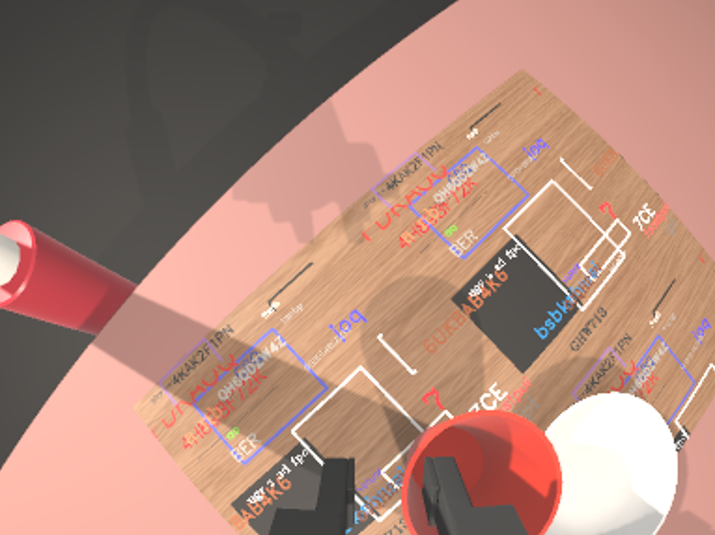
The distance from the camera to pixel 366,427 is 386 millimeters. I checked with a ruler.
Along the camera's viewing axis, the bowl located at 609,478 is 360 millimeters out.
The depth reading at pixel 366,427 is 386 millimeters.
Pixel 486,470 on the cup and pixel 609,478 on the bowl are 140 millimeters apart.
